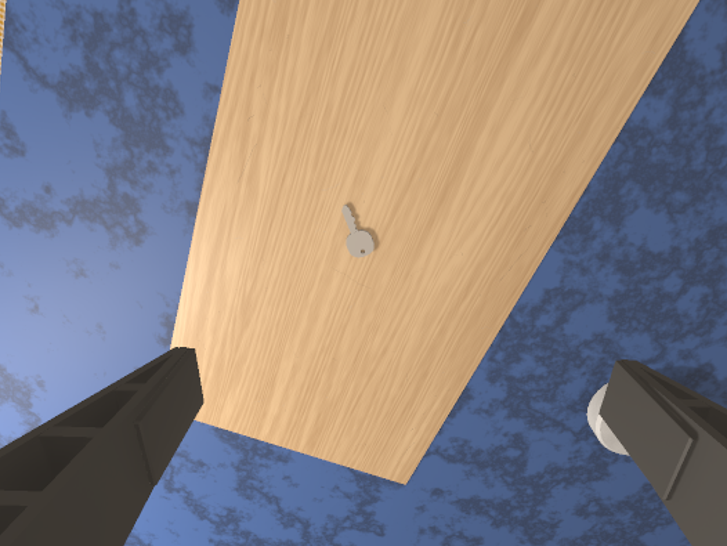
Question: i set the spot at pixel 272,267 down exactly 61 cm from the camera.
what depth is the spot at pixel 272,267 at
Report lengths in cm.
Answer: The spot at pixel 272,267 is at a depth of 61 centimetres.

